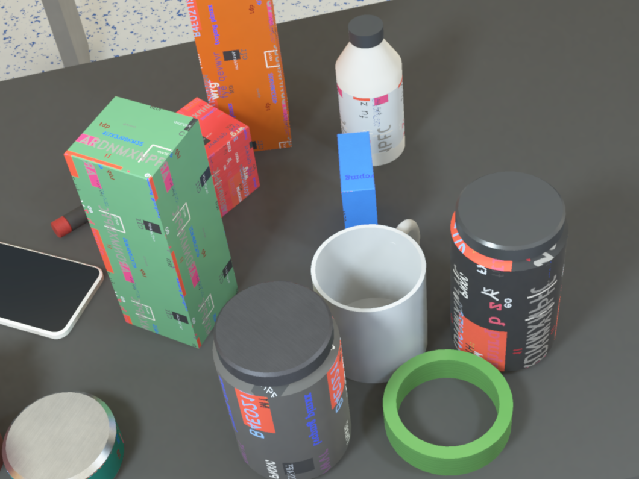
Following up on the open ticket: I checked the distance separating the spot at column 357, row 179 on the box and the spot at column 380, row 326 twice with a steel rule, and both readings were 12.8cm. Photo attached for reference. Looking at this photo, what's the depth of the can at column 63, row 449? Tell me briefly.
71.1cm.

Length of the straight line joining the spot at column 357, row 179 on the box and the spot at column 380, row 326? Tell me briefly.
Straight line: 12.8cm.

